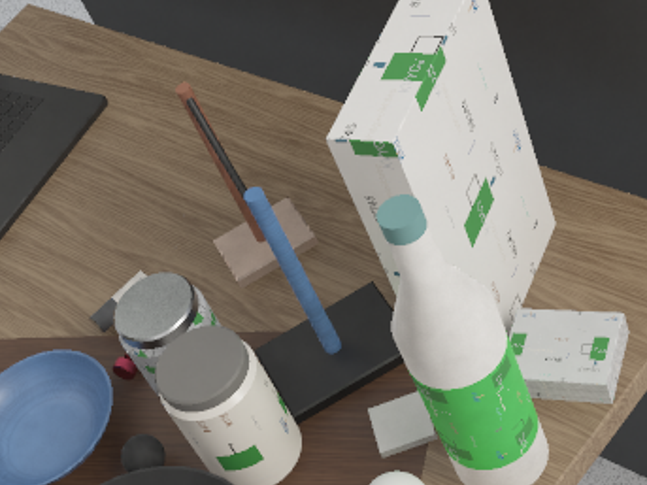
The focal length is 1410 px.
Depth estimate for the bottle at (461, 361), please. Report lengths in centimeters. It's about 99.9 cm away.
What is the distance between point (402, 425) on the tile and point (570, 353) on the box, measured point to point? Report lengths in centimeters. The distance is about 15 cm.
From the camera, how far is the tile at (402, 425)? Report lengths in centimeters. Maybe 119.2 cm.
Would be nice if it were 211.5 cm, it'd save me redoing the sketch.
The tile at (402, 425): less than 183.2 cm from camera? Yes
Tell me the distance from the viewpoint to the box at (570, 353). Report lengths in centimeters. The depth is 116.2 cm.
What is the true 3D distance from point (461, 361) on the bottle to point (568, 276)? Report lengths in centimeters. approx 28.3 cm
